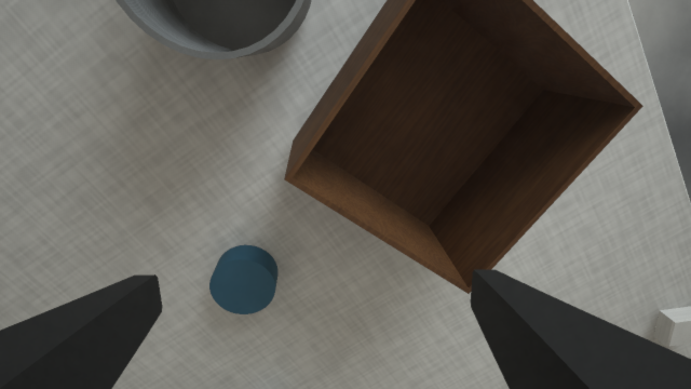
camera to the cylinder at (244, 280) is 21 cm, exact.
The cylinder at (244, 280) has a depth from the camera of 21 cm.
